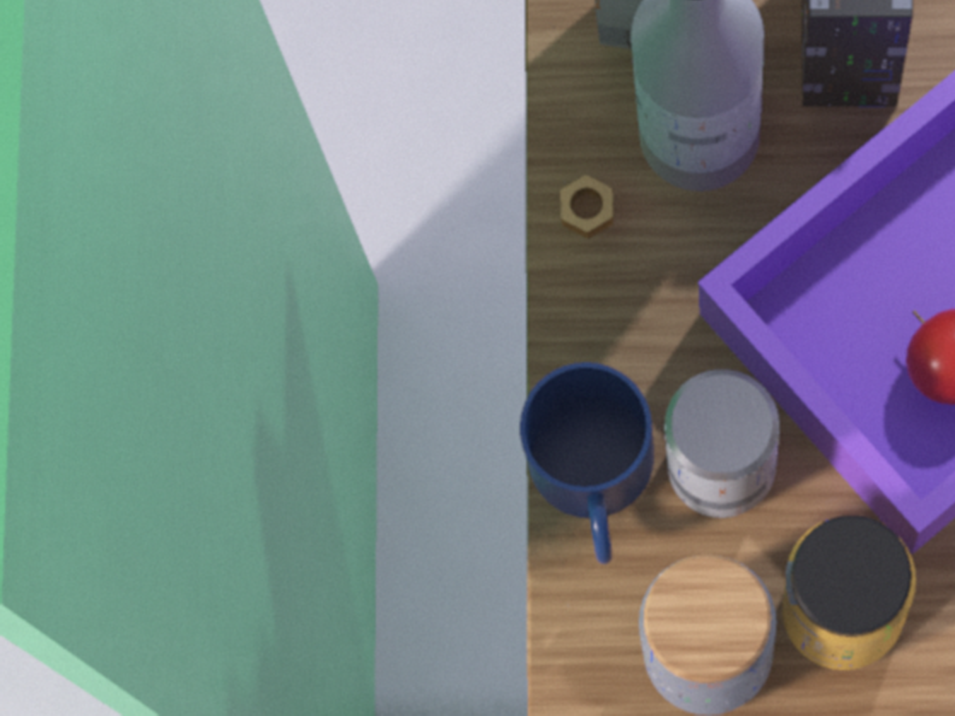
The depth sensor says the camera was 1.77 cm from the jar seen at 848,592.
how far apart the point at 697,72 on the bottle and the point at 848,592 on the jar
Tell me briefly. Looks like 0.31 m.
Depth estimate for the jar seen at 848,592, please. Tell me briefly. That 1.77 cm doesn't fit this picture. I'd estimate 1.77 m.
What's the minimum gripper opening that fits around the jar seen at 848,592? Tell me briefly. I'd estimate 0.07 m.
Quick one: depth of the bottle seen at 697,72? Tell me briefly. About 1.77 m.
